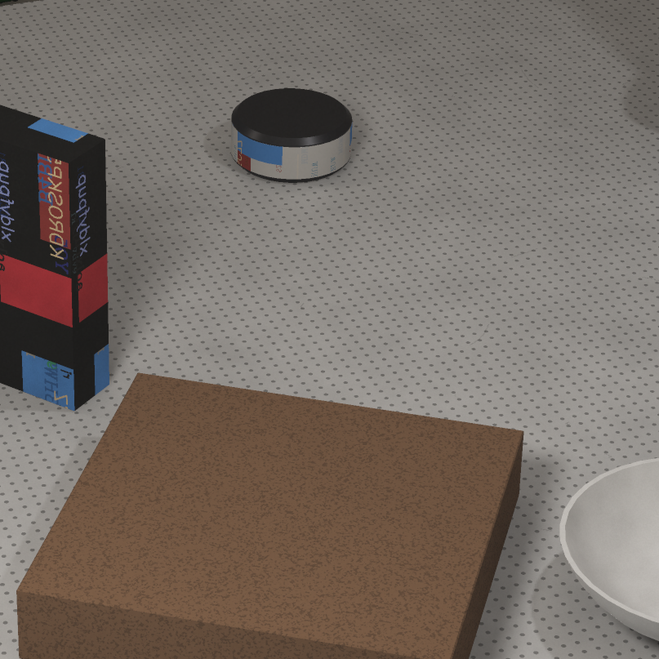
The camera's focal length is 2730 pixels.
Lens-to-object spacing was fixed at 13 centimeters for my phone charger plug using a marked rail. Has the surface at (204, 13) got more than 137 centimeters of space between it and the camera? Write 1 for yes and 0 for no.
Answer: 1
